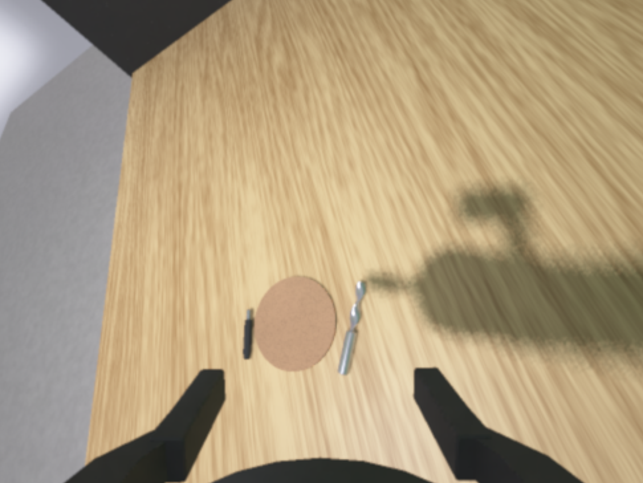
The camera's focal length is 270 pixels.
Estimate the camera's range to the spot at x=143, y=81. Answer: The spot at x=143, y=81 sits about 61cm away.
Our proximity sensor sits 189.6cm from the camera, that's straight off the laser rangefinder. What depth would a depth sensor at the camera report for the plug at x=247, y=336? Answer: I'd estimate 28.7cm.
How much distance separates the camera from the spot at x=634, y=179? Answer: 21.5cm.
